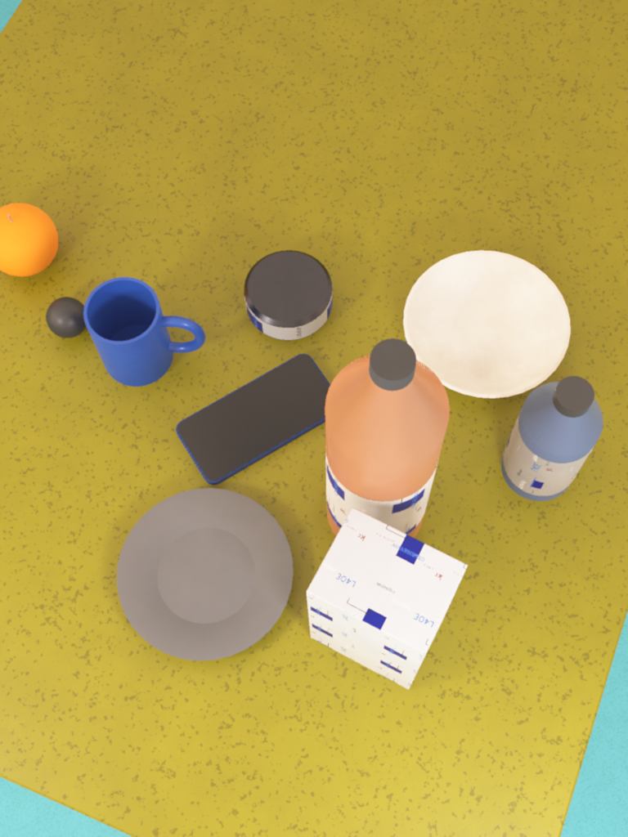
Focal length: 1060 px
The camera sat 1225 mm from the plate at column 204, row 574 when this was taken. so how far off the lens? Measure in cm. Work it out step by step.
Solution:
Depth ≈ 122.5 cm (from the question)
There's nothing to calculate: the depth is 122.5 cm.
